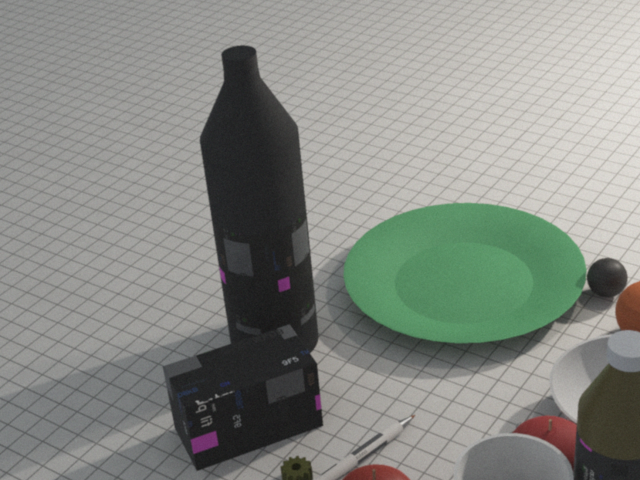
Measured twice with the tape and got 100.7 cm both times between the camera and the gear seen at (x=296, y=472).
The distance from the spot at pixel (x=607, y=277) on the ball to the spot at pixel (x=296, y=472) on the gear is 38.1 cm.
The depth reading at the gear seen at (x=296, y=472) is 100.7 cm.
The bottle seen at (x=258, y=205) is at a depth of 104.5 cm.
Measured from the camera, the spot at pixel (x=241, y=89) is 101.2 cm away.
